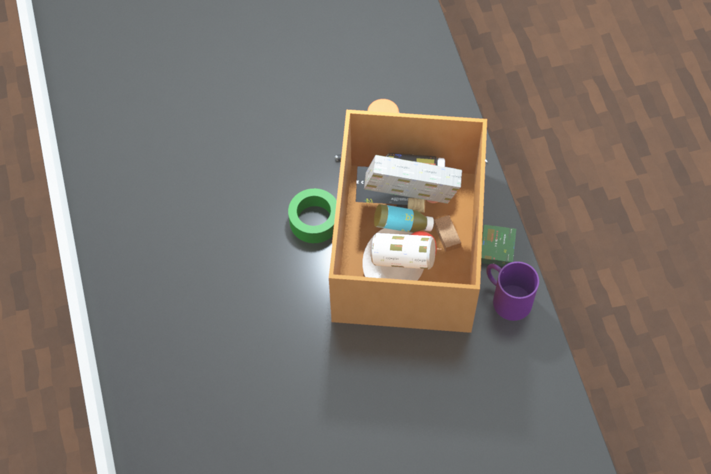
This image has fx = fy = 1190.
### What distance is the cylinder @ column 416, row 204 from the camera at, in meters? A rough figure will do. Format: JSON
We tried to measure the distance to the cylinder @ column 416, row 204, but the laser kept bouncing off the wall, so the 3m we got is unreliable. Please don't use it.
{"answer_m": 2.5}

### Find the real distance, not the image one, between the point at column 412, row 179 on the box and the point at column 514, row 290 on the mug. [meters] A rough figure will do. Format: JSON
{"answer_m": 0.4}

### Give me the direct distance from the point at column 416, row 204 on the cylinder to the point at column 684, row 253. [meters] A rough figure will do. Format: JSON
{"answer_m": 1.2}

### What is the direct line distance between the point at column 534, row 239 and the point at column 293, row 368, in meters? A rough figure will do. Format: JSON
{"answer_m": 1.1}

